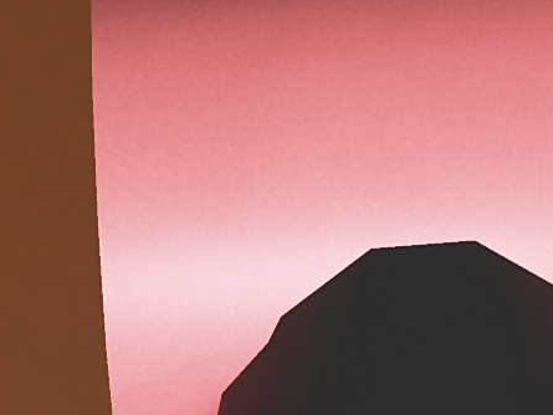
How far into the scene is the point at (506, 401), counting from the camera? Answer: Approximately 30.2 centimetres
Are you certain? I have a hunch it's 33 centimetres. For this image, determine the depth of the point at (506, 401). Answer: Approximately 30.2 centimetres
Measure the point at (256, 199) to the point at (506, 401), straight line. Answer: Approximately 4 centimetres
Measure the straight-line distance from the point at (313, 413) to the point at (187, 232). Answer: Approximately 2.8 centimetres
